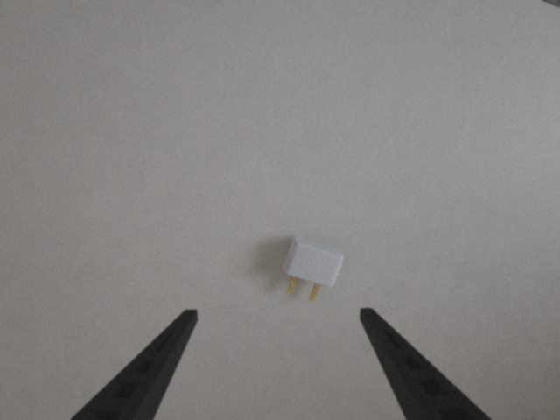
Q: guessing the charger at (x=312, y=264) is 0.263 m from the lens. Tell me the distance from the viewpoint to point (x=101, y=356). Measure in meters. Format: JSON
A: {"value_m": 0.247}
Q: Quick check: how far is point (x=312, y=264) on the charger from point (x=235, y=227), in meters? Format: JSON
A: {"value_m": 0.067}
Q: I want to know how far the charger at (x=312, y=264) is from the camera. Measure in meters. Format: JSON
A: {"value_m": 0.202}
